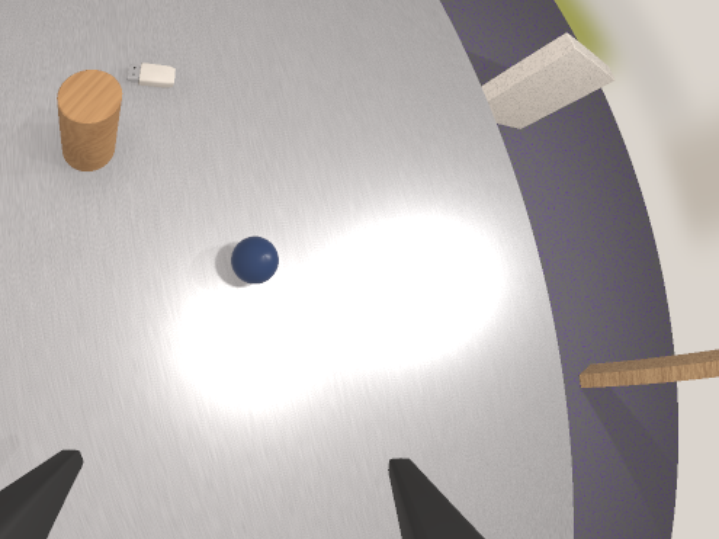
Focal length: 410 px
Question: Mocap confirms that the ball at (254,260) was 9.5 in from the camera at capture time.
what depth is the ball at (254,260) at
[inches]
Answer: 9.5

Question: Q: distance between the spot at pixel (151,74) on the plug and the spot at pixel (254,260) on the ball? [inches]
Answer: 6.3

